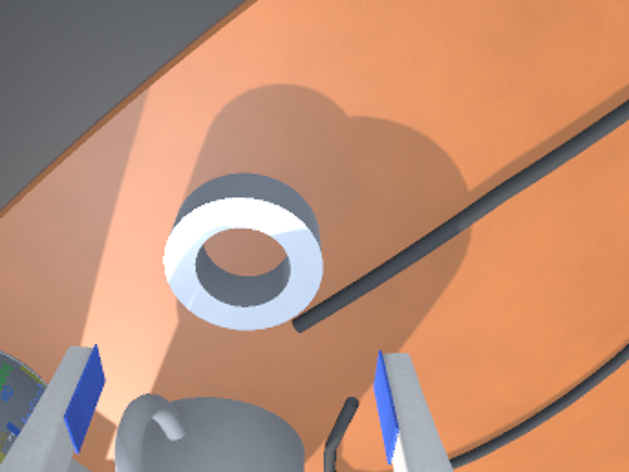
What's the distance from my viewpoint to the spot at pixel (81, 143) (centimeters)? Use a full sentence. The spot at pixel (81, 143) has a depth from the camera of 17.4 centimeters.
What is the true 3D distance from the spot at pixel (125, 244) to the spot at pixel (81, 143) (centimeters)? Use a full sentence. The distance from the spot at pixel (125, 244) to the spot at pixel (81, 143) is 4.2 centimeters.
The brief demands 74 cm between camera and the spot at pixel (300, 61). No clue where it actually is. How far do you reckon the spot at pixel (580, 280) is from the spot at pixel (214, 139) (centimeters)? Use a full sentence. From the spot at pixel (580, 280) to the spot at pixel (214, 139) it is 16.2 centimeters.
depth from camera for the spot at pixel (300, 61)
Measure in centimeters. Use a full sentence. The spot at pixel (300, 61) sits 16.4 centimeters from the camera.
